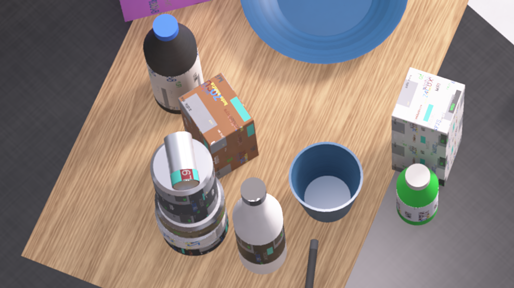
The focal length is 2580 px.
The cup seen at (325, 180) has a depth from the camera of 324 cm.
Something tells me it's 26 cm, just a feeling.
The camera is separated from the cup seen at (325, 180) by 324 cm.
